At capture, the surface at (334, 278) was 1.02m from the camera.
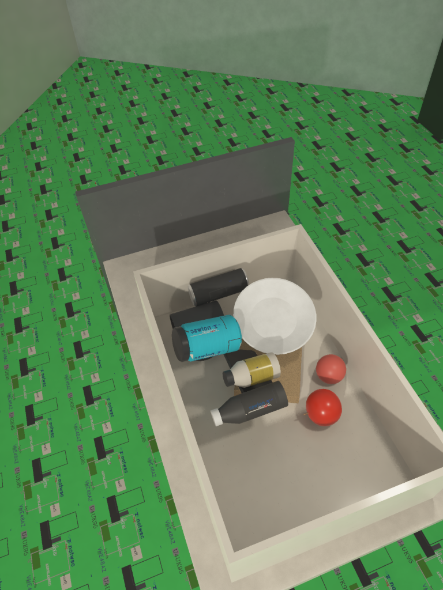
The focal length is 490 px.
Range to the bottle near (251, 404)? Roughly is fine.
approximately 0.87m

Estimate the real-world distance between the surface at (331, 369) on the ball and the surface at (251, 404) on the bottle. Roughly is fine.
approximately 0.23m

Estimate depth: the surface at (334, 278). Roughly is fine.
1.02m

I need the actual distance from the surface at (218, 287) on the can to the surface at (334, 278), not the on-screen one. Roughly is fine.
approximately 0.25m

